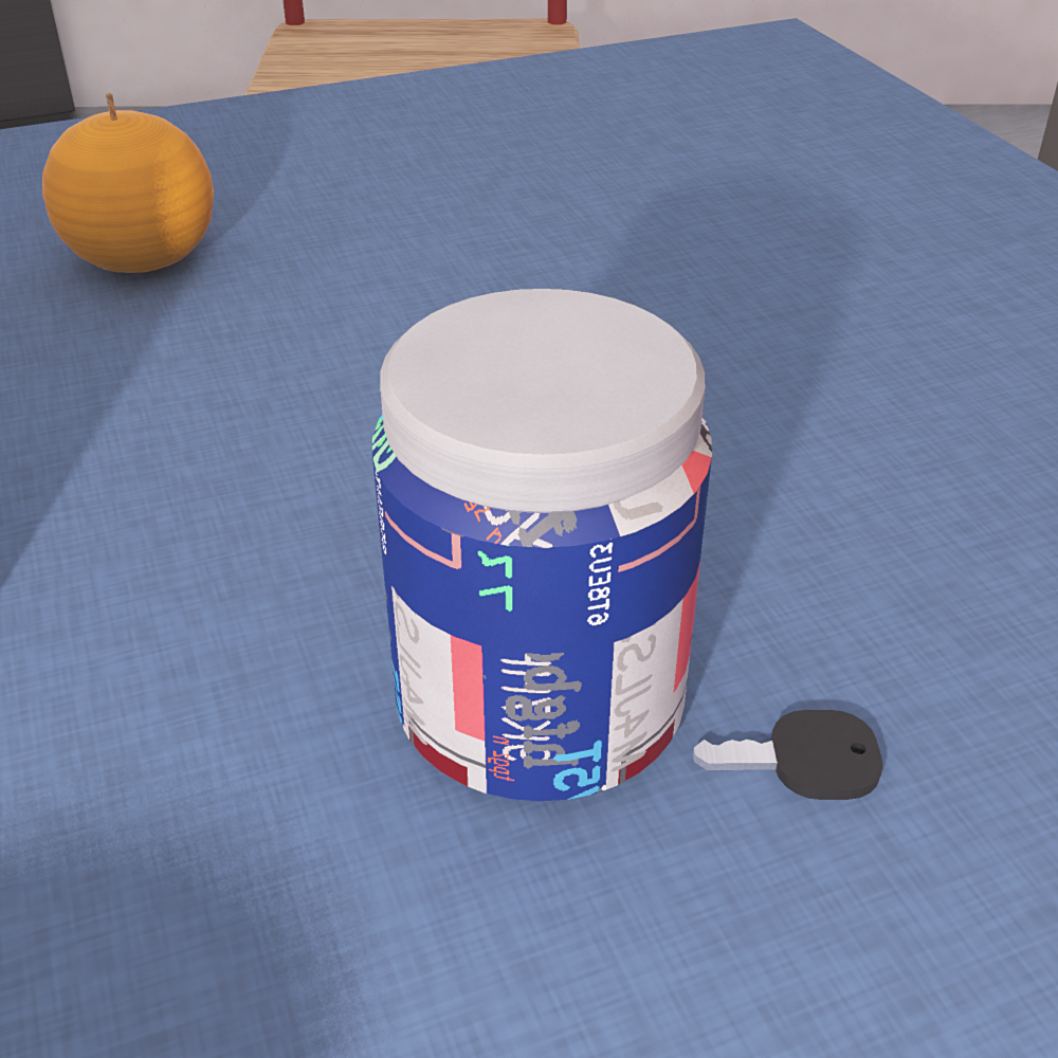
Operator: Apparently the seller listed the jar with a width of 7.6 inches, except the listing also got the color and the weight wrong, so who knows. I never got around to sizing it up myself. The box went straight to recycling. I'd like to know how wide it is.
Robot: 2.9 inches.
